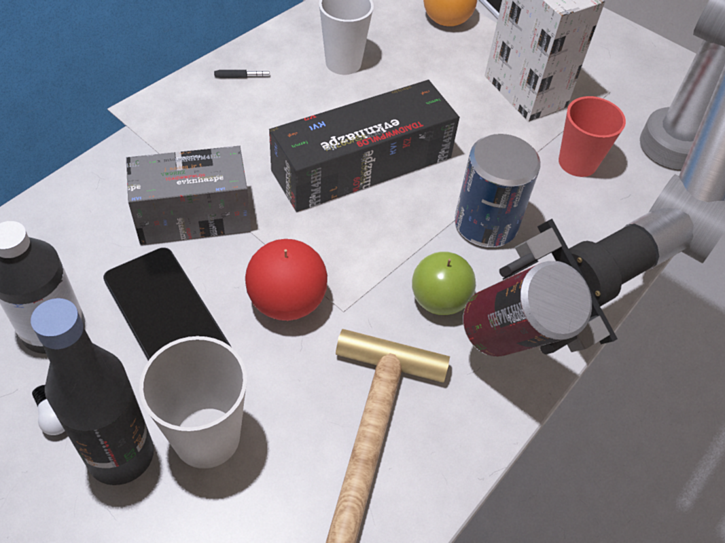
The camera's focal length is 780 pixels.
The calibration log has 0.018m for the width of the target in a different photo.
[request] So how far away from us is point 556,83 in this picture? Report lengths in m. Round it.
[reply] 0.97m
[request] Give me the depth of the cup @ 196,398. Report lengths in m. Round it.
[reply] 0.72m
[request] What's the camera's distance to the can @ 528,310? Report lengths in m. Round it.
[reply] 0.63m
